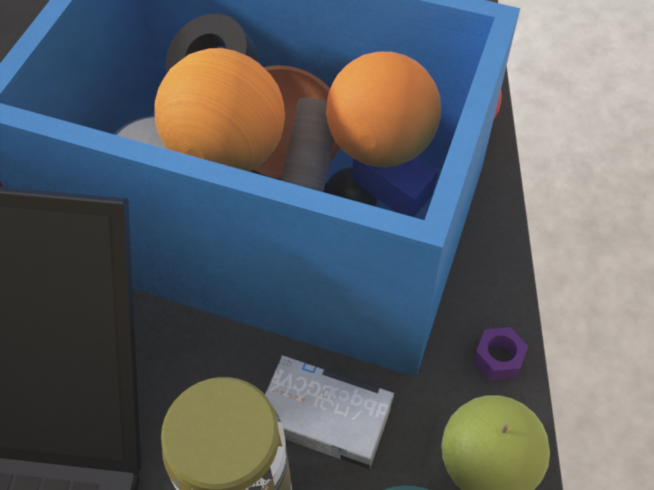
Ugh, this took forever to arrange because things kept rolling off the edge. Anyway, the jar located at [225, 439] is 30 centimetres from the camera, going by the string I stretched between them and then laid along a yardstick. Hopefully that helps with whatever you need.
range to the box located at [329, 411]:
39.4 centimetres
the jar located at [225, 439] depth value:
30 centimetres
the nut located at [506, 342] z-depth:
42.3 centimetres
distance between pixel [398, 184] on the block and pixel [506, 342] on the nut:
9.9 centimetres
